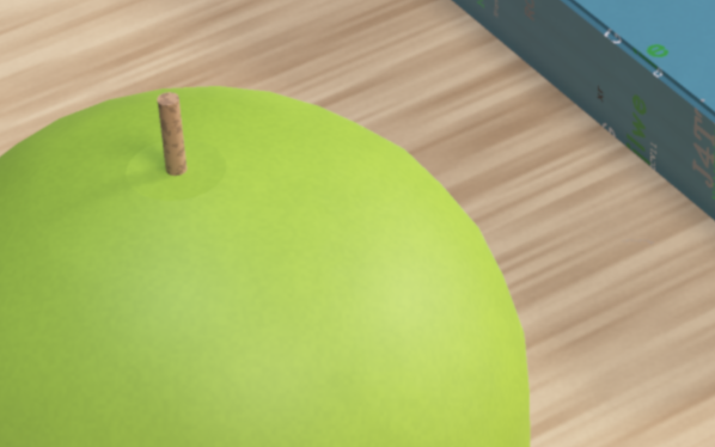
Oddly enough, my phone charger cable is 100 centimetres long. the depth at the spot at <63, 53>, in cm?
About 46.5 centimeters
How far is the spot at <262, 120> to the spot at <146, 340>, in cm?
About 3.7 centimeters
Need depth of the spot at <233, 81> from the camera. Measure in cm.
About 45.6 centimeters
